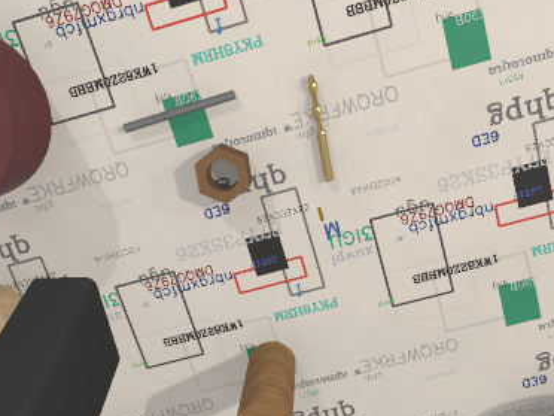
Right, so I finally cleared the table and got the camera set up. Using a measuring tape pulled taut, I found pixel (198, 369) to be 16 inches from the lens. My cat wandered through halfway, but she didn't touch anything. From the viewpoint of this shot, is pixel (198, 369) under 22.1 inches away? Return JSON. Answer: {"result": true}
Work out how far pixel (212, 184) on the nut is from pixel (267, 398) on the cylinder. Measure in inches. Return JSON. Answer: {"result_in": 5.4}
